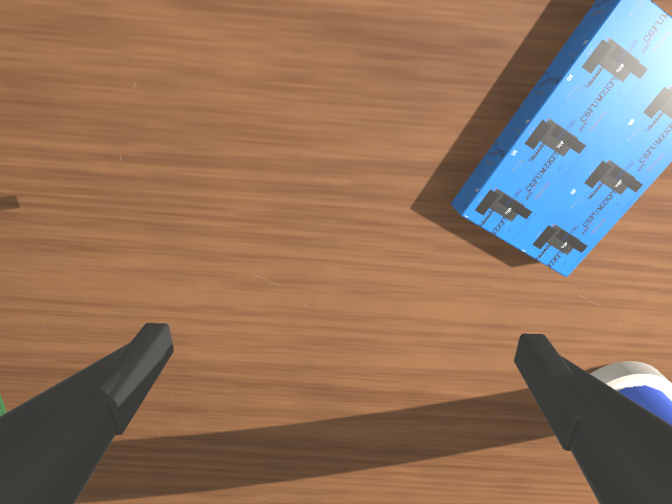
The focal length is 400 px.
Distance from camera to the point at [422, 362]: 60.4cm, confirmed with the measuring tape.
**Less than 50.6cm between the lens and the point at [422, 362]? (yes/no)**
no

